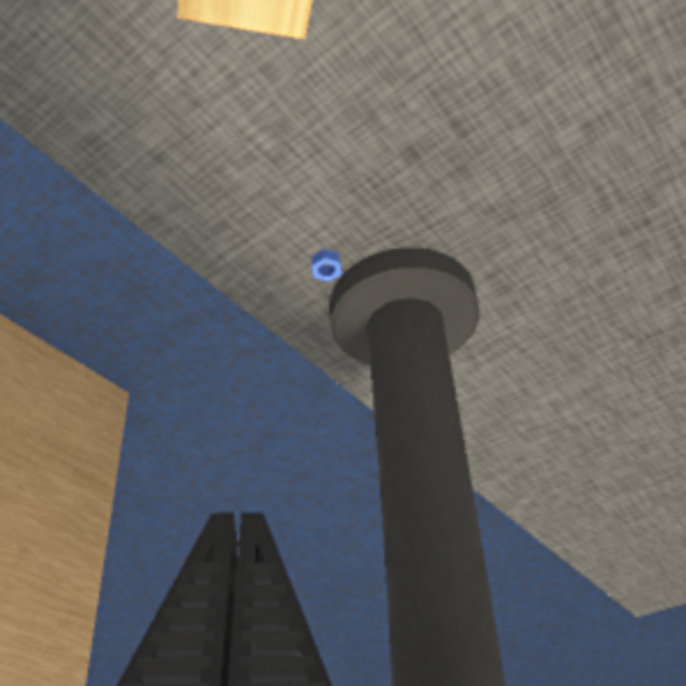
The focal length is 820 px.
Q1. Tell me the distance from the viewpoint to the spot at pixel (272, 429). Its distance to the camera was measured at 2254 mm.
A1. Depth: 2254 mm.

